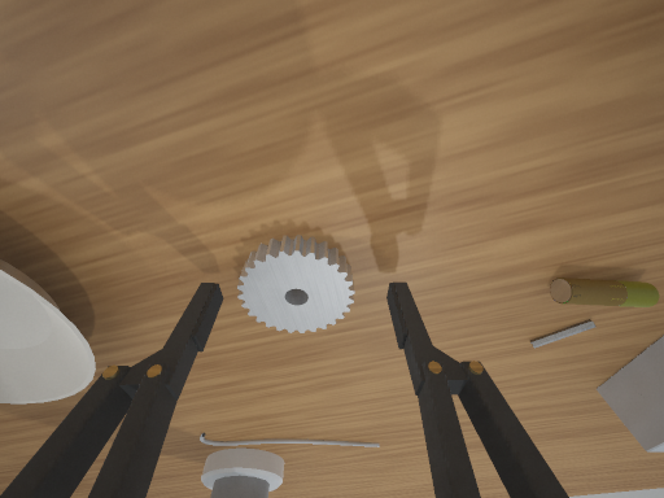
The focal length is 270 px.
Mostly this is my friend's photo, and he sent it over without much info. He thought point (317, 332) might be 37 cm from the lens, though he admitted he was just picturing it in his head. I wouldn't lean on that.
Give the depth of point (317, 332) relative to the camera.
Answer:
18 cm
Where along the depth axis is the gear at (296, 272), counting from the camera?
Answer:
13 cm
